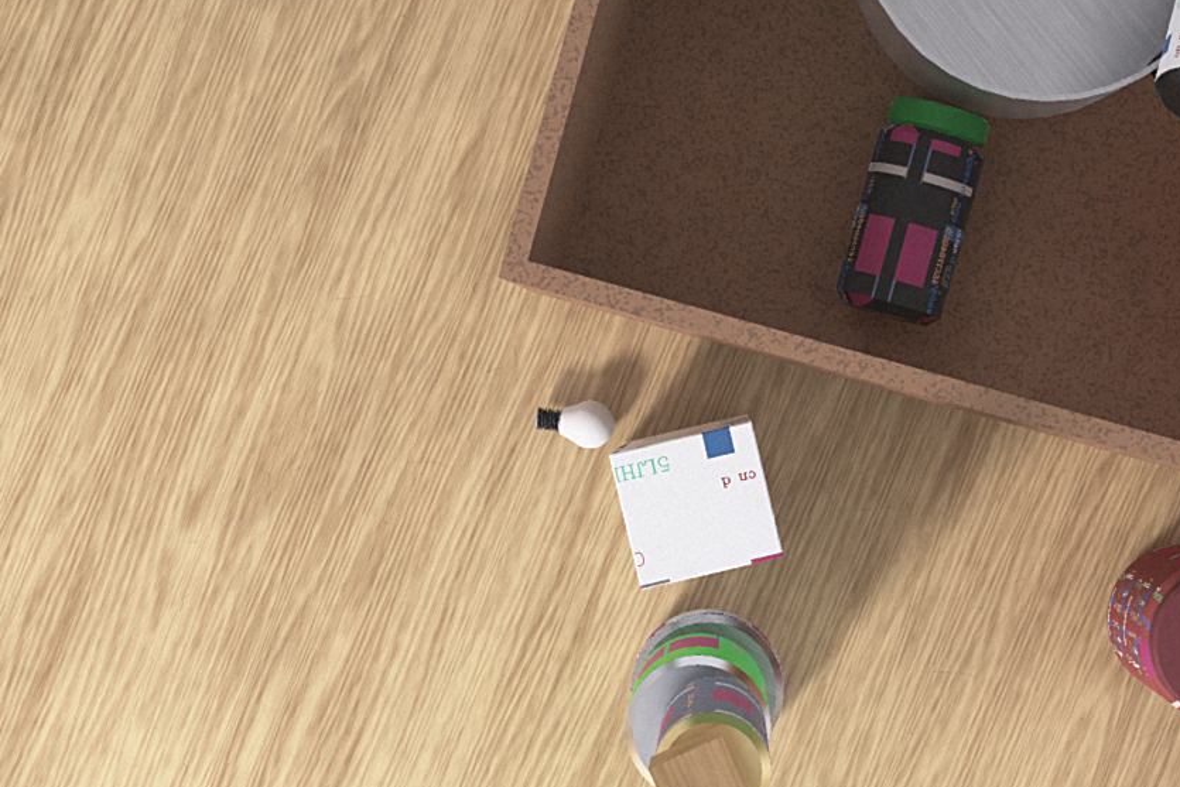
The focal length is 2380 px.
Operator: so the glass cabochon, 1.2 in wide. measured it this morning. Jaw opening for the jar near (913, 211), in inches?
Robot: 2.3
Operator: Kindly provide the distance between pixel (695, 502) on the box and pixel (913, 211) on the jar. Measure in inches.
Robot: 8.9
